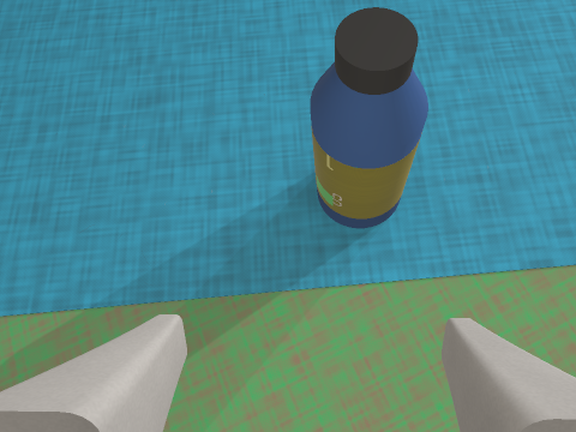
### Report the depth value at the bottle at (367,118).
roughly 171 mm

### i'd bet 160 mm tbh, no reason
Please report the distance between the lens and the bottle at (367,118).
roughly 171 mm

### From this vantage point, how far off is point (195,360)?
roughly 241 mm

